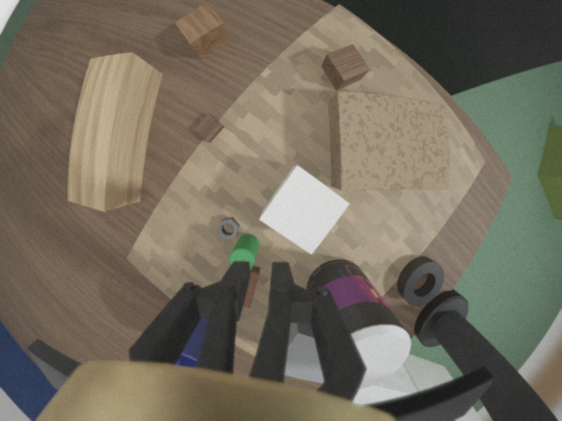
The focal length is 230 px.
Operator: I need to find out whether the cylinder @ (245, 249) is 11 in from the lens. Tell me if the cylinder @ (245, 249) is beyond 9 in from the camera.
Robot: No
